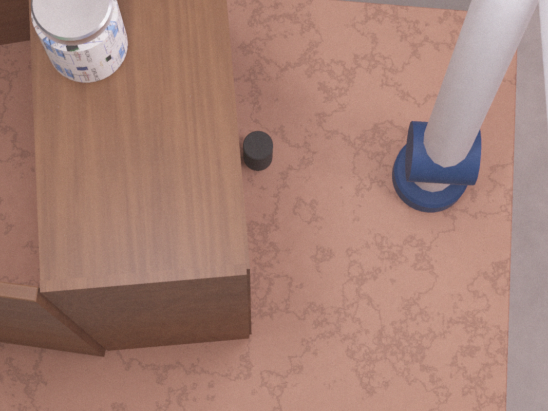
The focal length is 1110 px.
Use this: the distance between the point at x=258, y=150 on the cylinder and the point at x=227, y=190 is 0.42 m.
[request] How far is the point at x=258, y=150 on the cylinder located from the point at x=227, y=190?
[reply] 0.42 m
